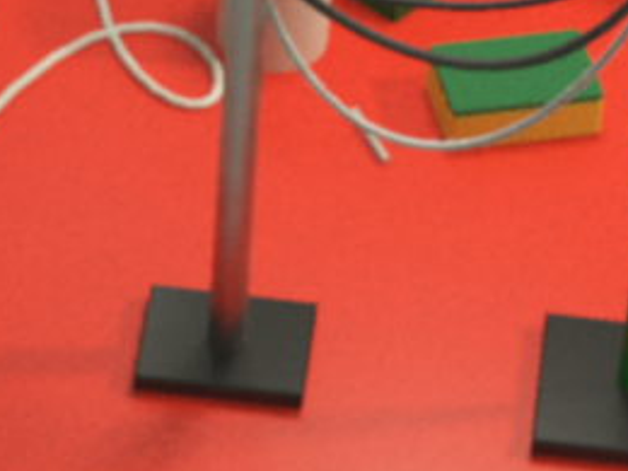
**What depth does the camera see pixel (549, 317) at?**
3.31 m

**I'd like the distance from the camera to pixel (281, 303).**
3.31 m

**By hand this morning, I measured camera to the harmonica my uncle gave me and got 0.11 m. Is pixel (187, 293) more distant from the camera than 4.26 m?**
no

